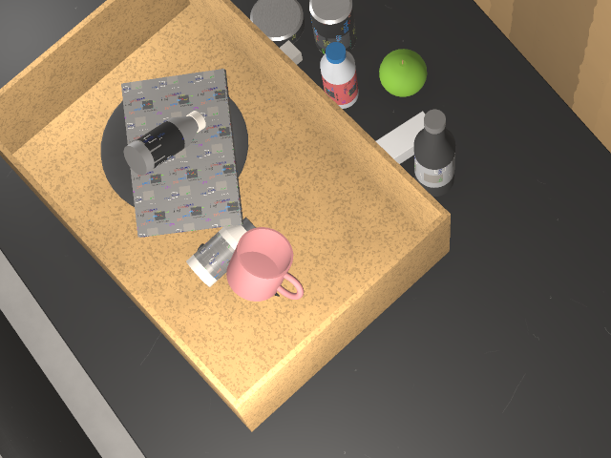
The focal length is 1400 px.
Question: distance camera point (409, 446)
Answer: about 2.02m

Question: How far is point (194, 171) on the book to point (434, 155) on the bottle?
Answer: about 0.36m

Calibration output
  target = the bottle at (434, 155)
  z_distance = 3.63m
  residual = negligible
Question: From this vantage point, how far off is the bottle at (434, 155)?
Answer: 3.63m

